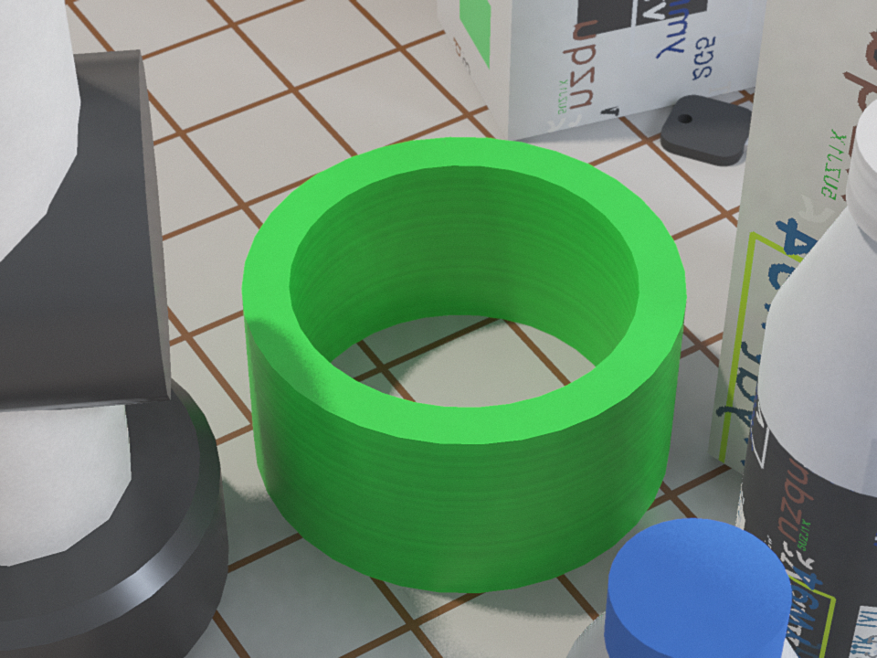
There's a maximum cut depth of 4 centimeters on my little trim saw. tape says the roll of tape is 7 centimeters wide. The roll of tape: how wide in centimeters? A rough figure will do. 7 centimeters
